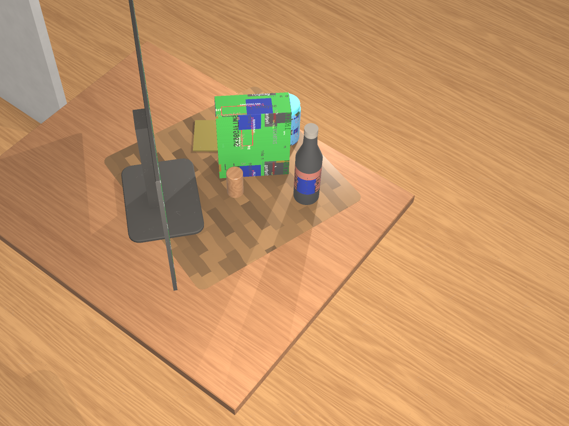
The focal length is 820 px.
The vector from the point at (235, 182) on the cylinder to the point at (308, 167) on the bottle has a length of 0.18 meters.
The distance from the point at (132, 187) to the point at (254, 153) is 0.3 meters.
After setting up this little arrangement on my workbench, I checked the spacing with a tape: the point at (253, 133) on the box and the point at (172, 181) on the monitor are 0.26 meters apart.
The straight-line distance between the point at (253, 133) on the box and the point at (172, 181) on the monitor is 0.26 meters.
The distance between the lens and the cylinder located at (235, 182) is 2 meters.
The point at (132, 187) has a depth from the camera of 2.05 meters.
